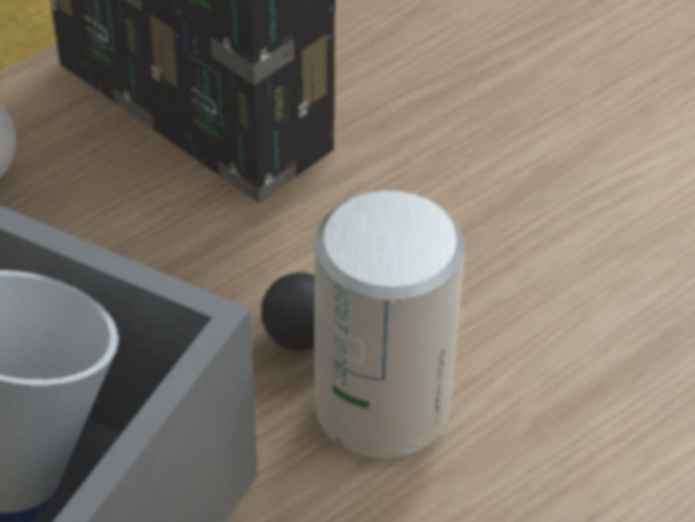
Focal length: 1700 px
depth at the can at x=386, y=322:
737 millimetres
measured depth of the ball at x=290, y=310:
832 millimetres
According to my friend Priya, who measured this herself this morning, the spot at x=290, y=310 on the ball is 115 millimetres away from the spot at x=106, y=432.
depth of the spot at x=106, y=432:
878 millimetres
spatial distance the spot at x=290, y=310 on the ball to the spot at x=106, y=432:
115 millimetres
